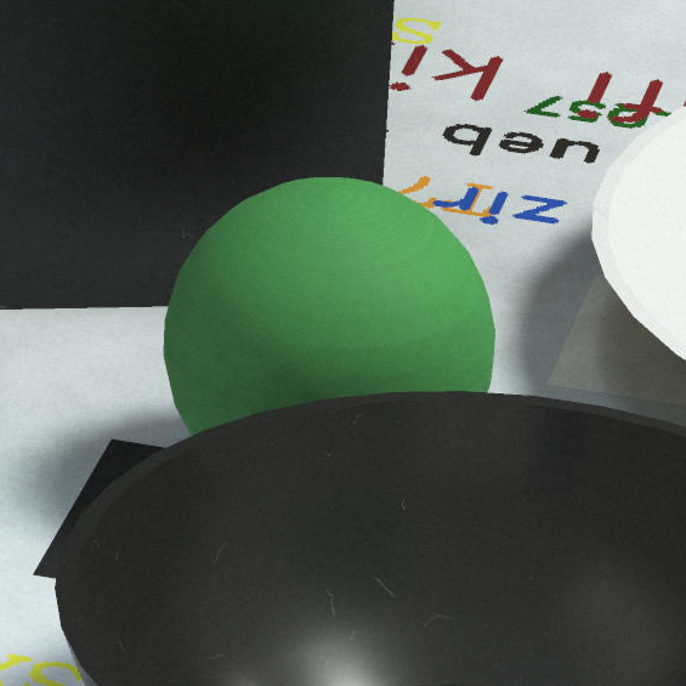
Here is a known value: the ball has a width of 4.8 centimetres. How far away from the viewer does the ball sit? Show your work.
Real size ≈ 4.8 cm (as stated)
Edges: (165, 319), (477, 273)
Apparent size = √((477 - 165)² + (319 - 273)²) = 315 px
Focal length ≈ 5400 px
Depth = focal length · real size / apparent size = 5400 · 4.8 / 315 = 82.3 cm
